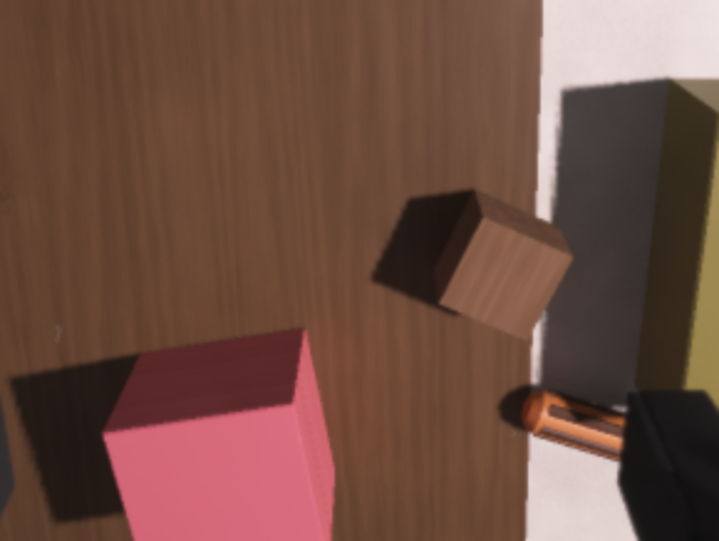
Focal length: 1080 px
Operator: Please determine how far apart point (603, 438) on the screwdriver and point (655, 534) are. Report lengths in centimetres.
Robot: About 22 centimetres, straight-line.
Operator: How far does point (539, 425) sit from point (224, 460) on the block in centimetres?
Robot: approx 10 centimetres
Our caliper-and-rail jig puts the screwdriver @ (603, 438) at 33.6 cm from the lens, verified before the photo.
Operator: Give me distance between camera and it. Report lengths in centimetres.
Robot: Depth: 33.6 centimetres.
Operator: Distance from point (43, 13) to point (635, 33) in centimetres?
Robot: I get 16.8 centimetres.
